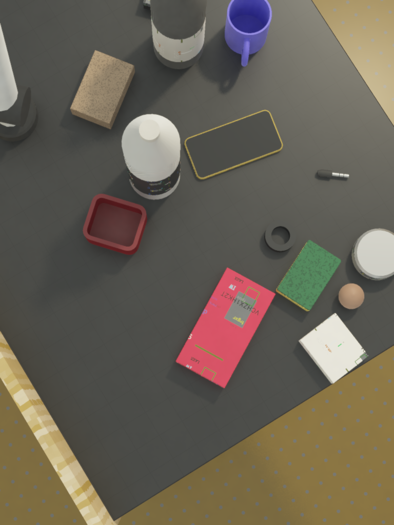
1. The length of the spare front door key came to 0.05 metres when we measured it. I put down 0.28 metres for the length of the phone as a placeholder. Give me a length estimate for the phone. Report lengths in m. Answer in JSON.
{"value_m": 0.16}
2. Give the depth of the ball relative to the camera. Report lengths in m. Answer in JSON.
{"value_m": 1.76}
